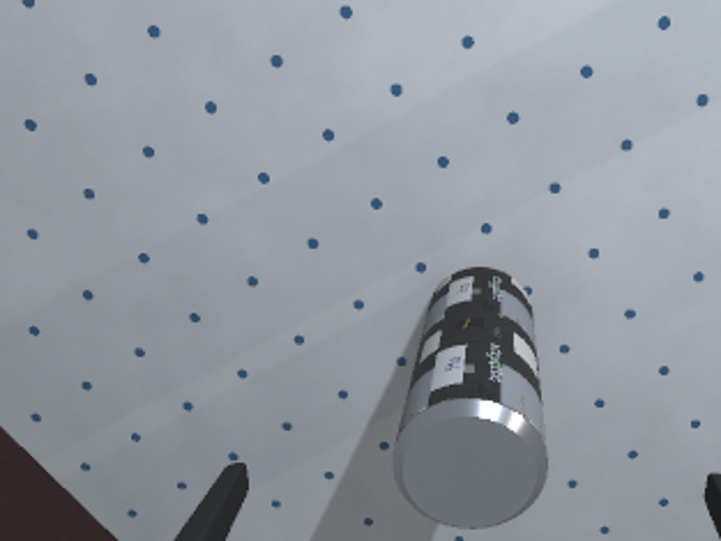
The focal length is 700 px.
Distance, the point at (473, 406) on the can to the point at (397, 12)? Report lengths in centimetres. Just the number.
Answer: 18
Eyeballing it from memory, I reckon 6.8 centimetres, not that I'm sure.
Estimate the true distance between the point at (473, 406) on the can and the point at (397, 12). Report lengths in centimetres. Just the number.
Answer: 18
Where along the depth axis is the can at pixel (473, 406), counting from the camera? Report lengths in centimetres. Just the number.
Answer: 22.2
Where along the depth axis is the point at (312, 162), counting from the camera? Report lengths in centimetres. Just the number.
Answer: 34.1
